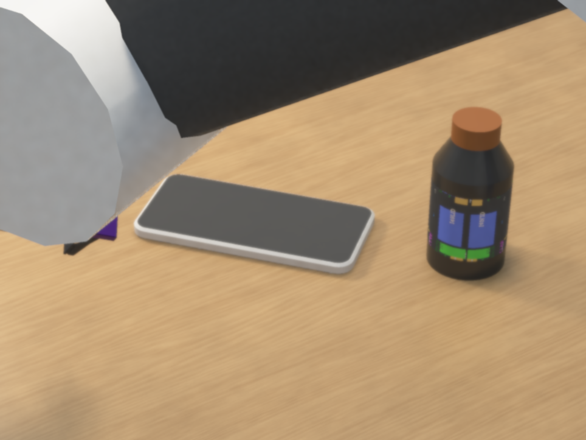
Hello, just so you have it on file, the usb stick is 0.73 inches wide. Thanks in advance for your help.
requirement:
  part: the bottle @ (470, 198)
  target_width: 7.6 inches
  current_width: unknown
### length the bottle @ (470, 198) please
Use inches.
It's 4.3 inches long.

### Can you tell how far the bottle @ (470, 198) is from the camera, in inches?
It's 36.3 inches away.

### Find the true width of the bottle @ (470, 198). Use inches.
Looks like 1.9 inches.

